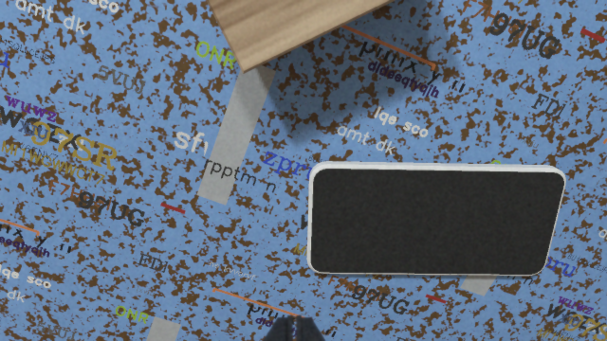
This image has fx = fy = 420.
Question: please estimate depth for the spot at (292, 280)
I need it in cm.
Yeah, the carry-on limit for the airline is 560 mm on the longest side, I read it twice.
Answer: 26.1

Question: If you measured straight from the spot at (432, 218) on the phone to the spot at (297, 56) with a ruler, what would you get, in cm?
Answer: 11.6

